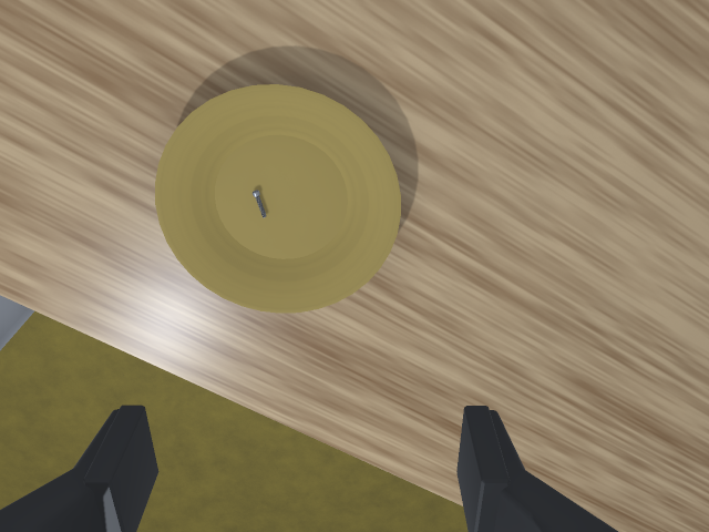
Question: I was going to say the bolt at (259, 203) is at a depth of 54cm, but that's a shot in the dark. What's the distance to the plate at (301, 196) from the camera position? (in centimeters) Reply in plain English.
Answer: Approximately 39.8cm.

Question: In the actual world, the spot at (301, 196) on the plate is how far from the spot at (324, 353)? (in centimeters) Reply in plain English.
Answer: My estimate is 13.1cm.

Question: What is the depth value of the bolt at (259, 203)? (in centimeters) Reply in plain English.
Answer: I'd say 39.6cm.

